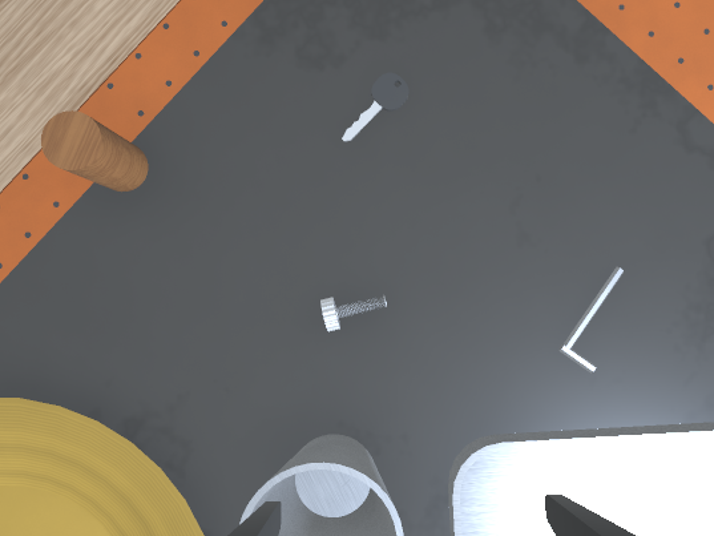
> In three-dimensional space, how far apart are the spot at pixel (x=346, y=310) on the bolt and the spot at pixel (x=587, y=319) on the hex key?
14.5 cm.
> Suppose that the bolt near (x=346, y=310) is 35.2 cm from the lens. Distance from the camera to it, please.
35.2 cm.
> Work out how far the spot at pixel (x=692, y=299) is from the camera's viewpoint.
36 cm.
